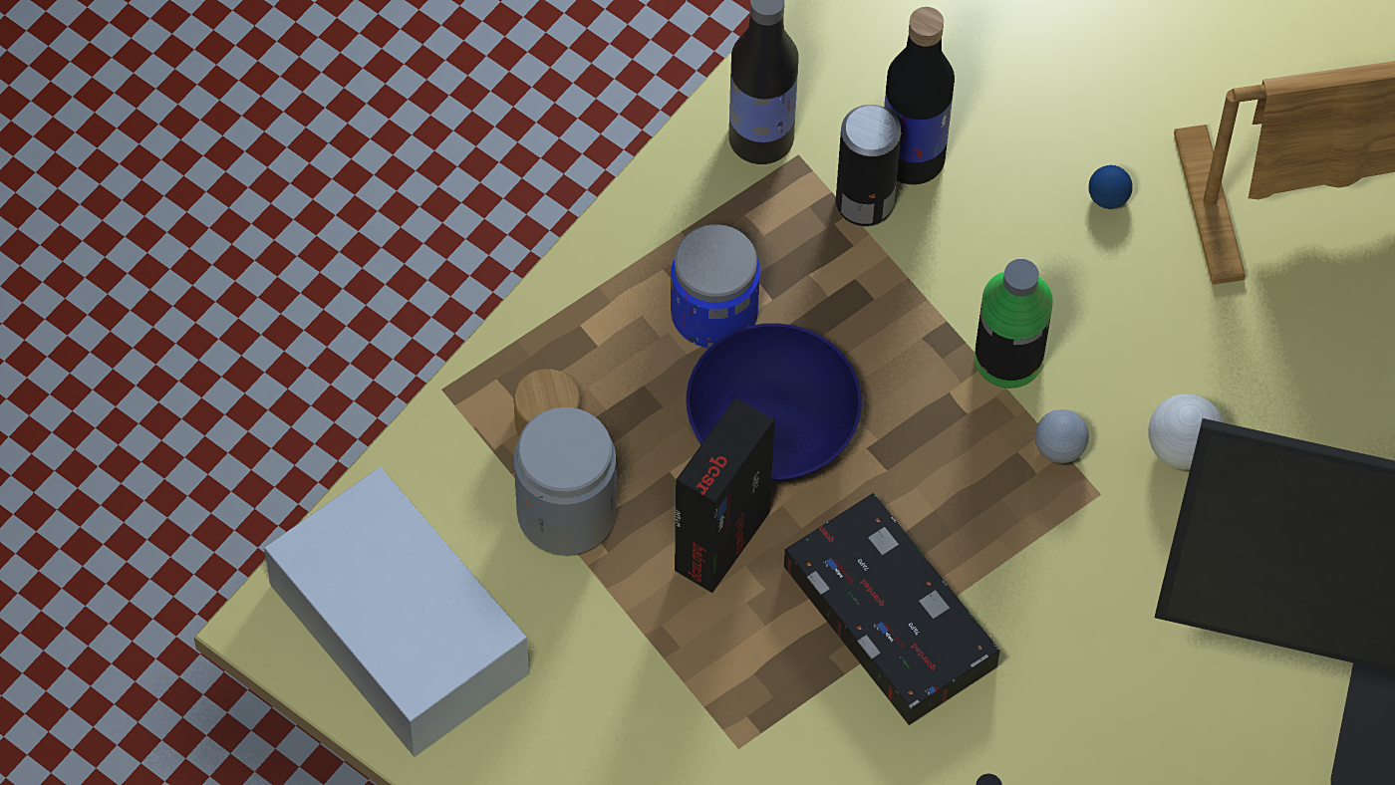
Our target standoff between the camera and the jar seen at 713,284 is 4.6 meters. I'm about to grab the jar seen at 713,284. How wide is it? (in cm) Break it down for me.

Distance from the camera ≈ 394.3 cm
Opposite edges: (671, 285), (758, 285)
Apparent size = 758 - 671 = 87 px
Focal length ≈ 4500 px
Real size = distance from the camera × apparent size / focal length = 394.3 × 87 / 4500 = 7.6 cm
